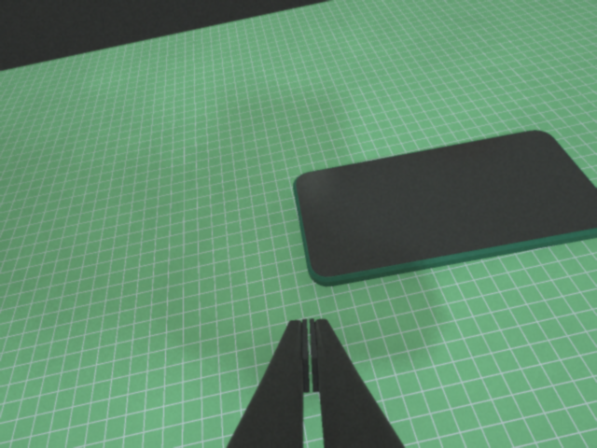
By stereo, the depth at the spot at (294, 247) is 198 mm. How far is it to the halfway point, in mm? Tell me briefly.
Going by the figure you gave, it's 99 mm.
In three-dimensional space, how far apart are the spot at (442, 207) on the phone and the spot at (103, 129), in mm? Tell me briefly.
Straight line: 250 mm.
